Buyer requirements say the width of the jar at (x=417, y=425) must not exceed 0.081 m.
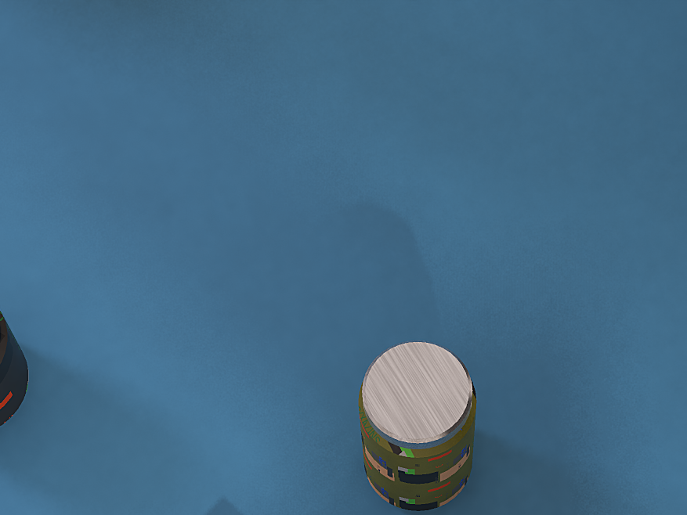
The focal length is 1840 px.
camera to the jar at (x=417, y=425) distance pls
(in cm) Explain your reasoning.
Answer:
True size ≈ 6.8 cm
Edges: (360, 425), (474, 425)
Size in the image = 474 - 360 = 114 px
Distance = focal length * true size / size in the image = 1840 * 6.8 / 114 = 109.8 cm
